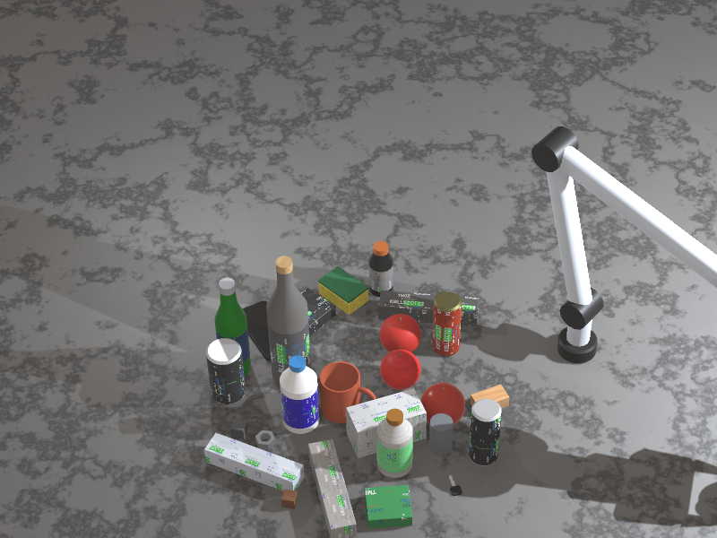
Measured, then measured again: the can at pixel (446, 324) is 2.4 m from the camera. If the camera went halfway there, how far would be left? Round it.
1.2 m

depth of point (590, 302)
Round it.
2.4 m

